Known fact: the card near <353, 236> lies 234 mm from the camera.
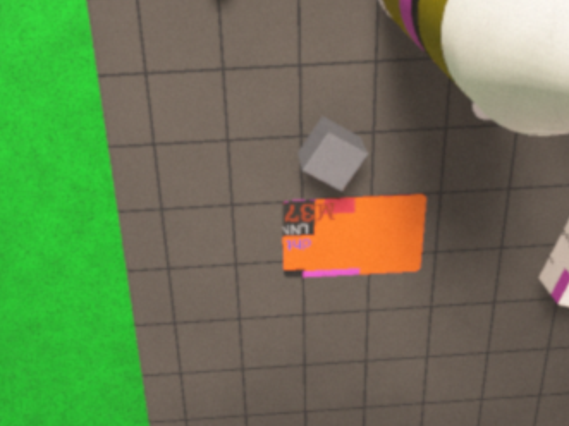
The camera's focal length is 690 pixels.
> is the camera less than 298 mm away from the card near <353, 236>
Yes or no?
yes
